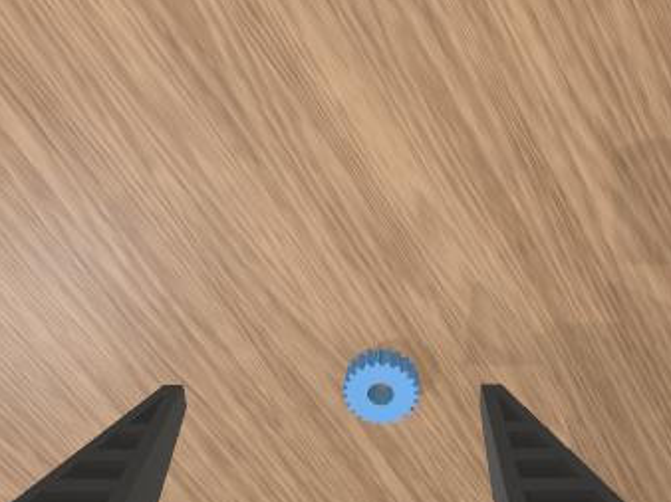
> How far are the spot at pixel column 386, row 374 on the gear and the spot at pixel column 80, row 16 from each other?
23cm
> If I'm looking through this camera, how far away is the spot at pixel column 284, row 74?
36.3cm
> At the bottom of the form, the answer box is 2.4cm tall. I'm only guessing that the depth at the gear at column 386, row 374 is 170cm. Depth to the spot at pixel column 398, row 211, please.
38.6cm
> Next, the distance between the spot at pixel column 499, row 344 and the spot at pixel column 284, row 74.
18.1cm
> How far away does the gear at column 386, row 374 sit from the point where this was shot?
41.1cm
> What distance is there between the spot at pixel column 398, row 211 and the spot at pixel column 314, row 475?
18.2cm
